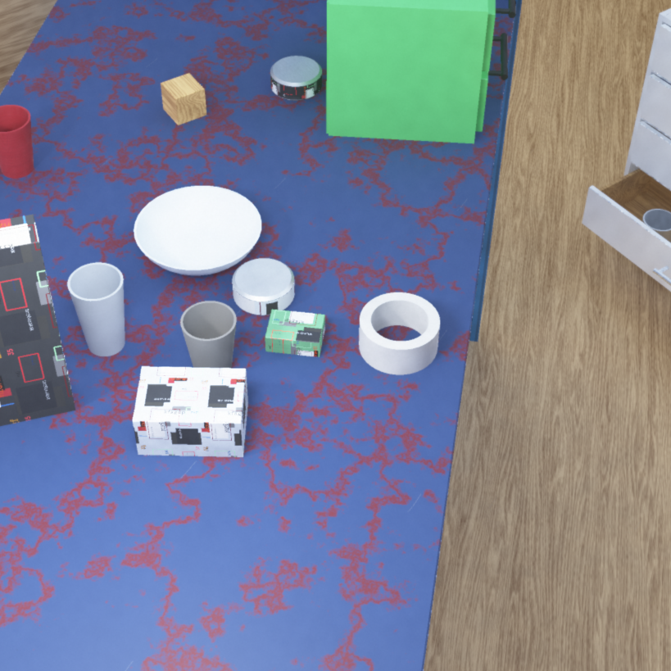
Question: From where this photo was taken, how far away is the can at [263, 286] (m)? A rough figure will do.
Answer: 1.7

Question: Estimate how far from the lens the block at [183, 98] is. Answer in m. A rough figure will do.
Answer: 2

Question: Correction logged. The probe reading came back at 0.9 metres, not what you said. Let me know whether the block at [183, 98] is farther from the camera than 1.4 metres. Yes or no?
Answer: no

